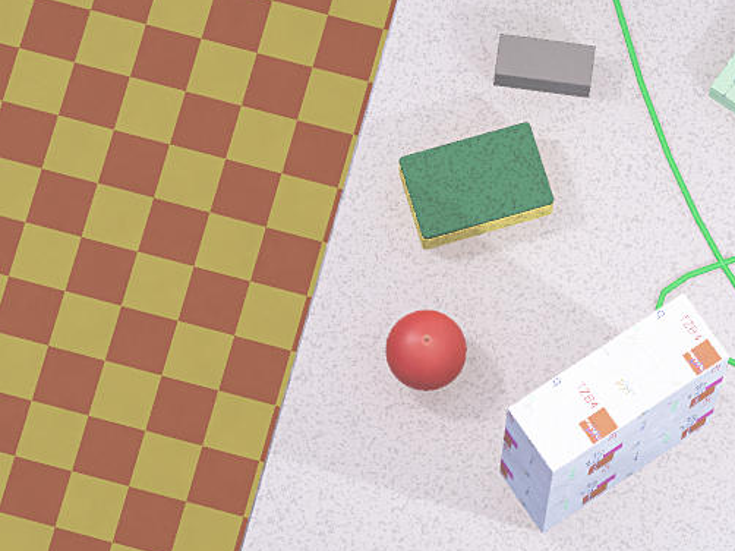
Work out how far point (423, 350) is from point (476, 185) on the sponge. 0.16 m
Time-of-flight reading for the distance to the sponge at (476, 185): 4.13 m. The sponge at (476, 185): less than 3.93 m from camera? no
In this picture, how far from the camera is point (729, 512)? 4.08 m
